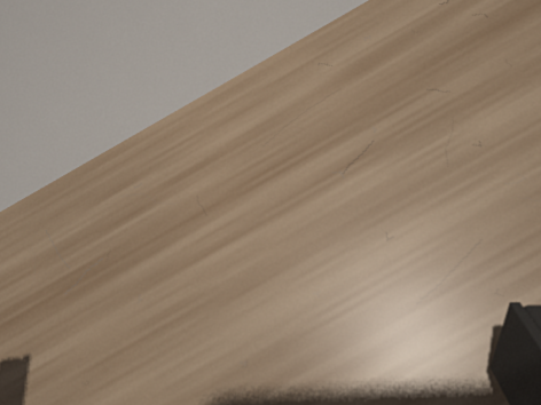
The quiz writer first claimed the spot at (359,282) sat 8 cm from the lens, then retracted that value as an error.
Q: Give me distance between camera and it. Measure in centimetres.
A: It's 10 cm away.
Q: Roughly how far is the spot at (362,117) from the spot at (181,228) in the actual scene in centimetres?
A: I get 5 cm.
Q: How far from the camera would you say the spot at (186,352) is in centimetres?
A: Roughly 11 cm from the viewpoint.
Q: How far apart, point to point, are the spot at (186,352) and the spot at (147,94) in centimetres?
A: approx 7 cm
